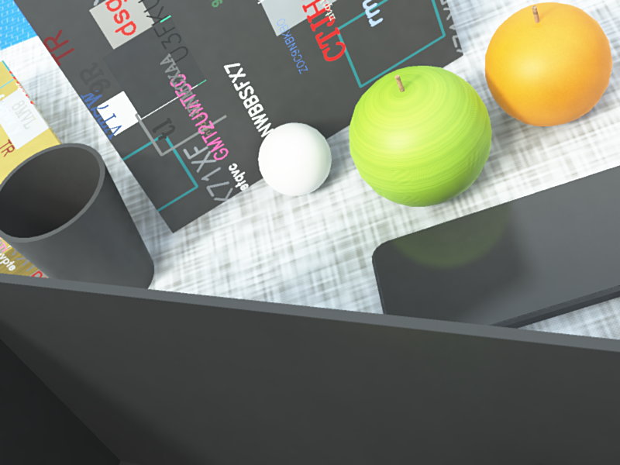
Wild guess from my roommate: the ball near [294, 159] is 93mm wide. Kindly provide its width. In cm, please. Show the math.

Distance: about 63.2 cm
Opposite edges: (259, 159), (331, 159)
Apparent size = 331 - 259 = 72 px
Focal length: about 1090 px
True size = distance * apparent size / focal length = 63.2 * 72 / 1090 = 4.2 cm
